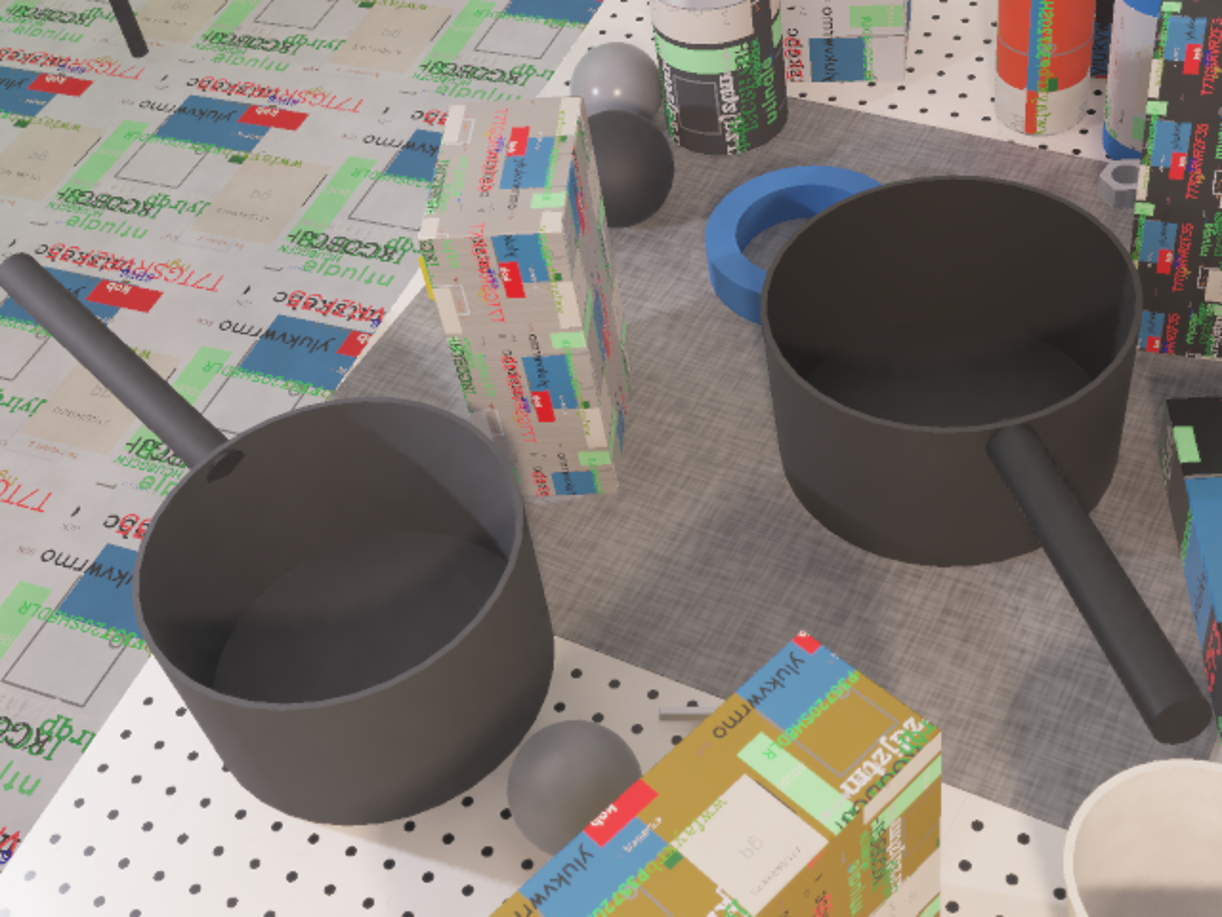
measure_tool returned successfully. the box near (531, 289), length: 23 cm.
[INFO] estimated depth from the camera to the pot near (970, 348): 101.6 cm
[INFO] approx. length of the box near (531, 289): 23 cm
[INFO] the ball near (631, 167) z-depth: 108.9 cm
